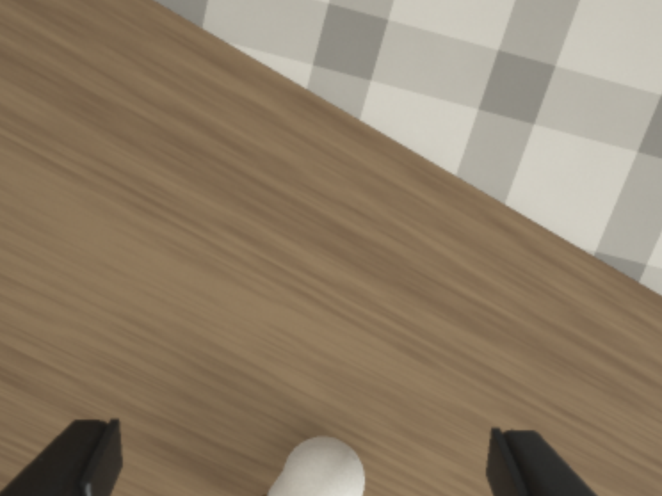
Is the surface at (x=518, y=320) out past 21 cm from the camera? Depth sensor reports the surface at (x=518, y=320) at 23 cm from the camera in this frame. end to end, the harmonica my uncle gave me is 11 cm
yep
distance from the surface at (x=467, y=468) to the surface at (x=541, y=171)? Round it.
11 cm
